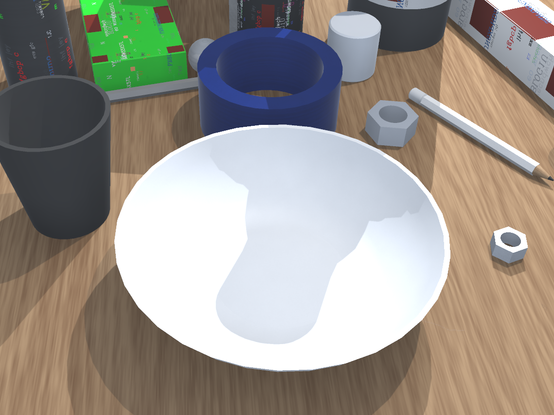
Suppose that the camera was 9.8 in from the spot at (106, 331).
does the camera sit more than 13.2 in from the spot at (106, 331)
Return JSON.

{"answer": false}

